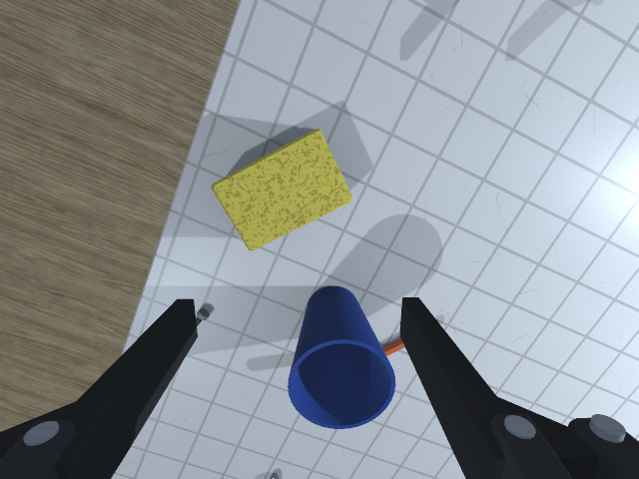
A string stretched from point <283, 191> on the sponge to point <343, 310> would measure 10.5 cm.
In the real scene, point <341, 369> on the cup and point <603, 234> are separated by 27.3 cm, point to point.
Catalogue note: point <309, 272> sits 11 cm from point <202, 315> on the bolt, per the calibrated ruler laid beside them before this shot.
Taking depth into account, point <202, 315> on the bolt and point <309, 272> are 11 cm apart.
